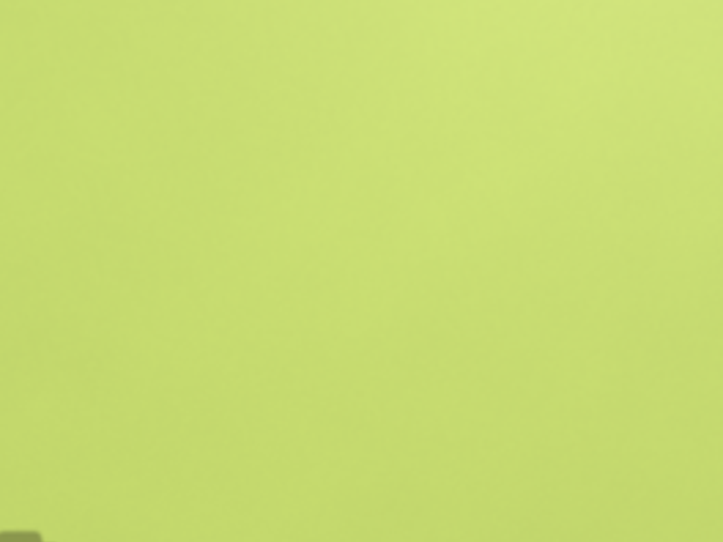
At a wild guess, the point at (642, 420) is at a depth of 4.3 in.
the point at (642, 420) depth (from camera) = 5.7 in
